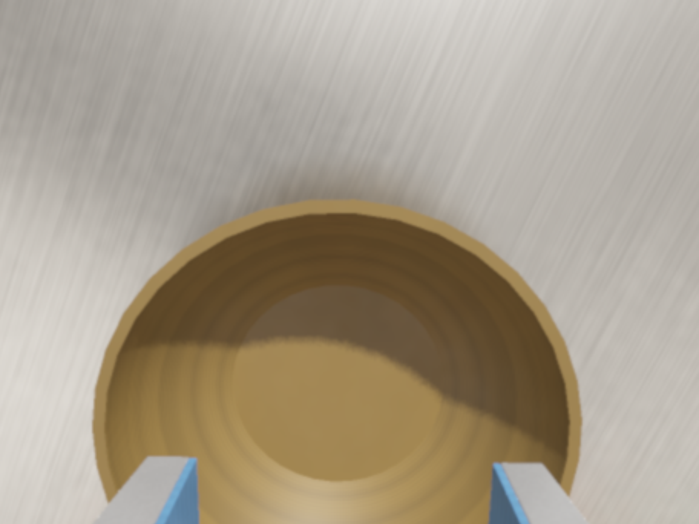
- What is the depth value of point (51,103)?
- About 15.8 centimetres
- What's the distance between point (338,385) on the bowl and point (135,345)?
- About 6.1 centimetres
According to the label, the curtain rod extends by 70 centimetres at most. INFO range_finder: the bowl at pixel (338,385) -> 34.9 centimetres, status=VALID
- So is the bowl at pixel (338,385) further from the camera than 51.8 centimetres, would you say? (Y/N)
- N
